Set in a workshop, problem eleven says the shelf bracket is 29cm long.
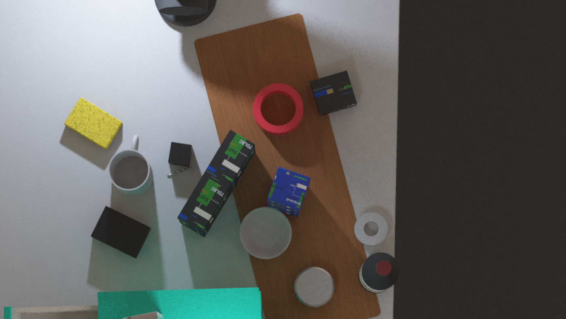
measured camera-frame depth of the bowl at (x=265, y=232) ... 411cm
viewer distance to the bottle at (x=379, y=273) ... 381cm
